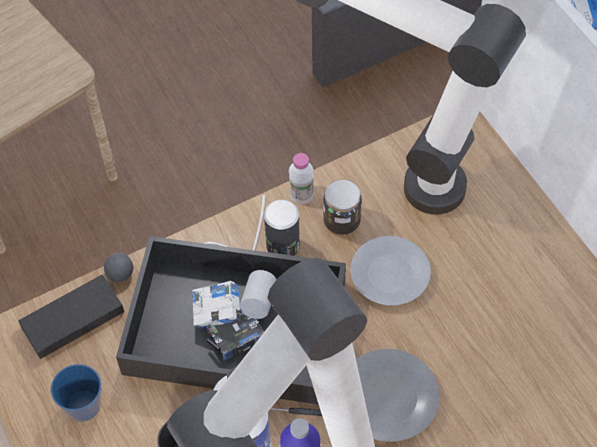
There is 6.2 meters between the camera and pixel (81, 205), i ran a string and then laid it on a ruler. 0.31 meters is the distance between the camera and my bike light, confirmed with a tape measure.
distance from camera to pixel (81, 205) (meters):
6.2
